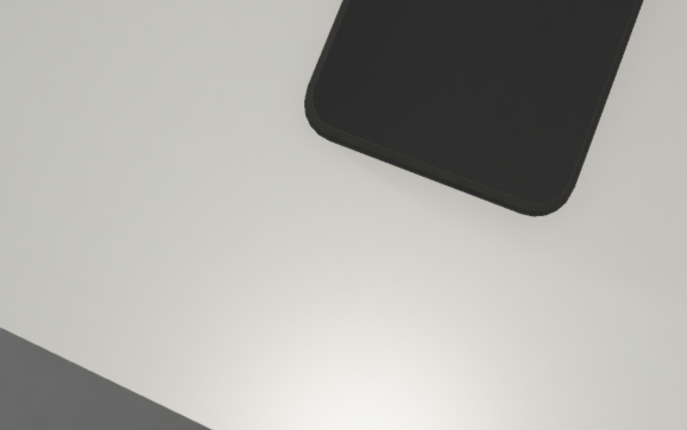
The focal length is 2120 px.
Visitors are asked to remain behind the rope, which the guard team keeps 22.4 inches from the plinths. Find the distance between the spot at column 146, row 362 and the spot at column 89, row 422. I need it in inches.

They're about 4.1 inches apart.

